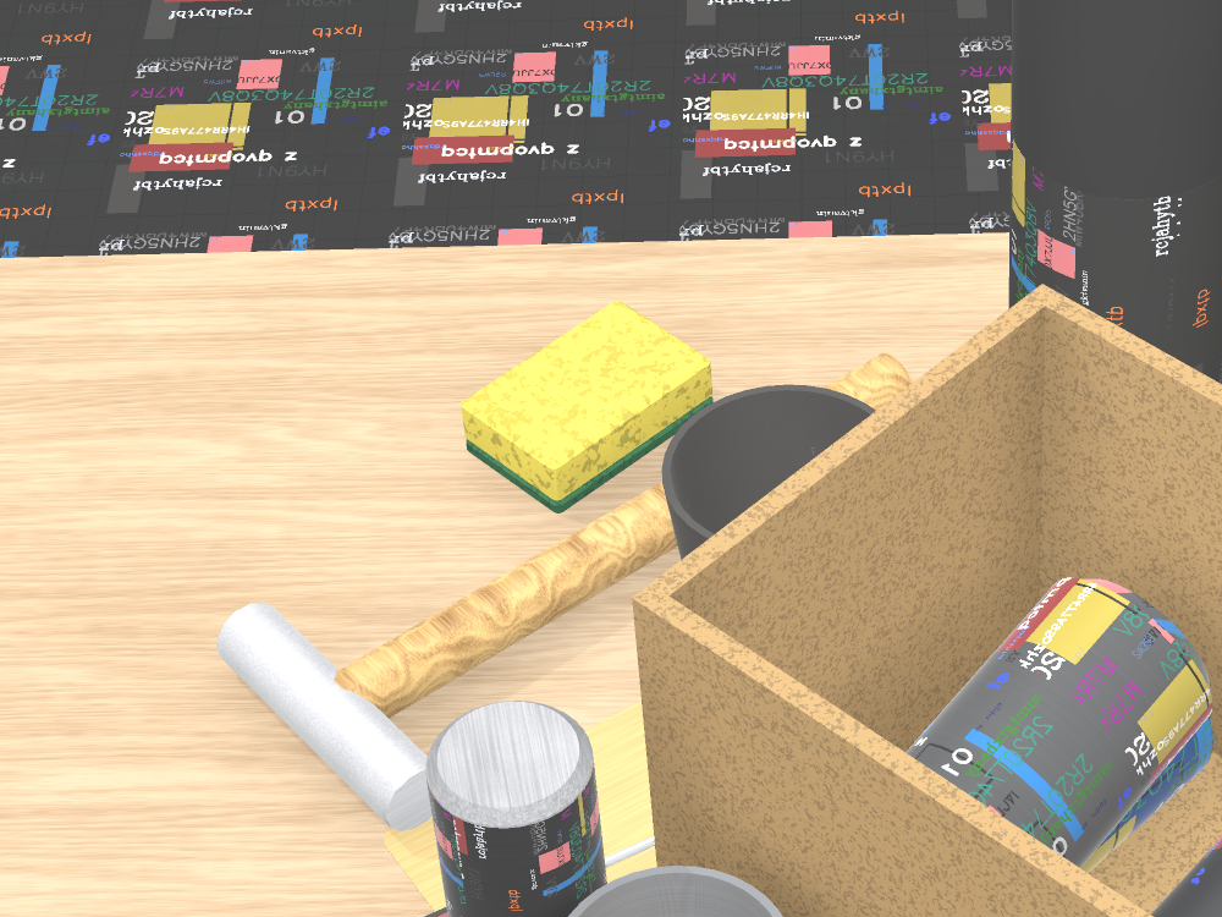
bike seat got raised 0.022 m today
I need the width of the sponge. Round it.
Approximately 0.06 m.
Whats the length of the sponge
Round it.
Approximately 0.09 m.
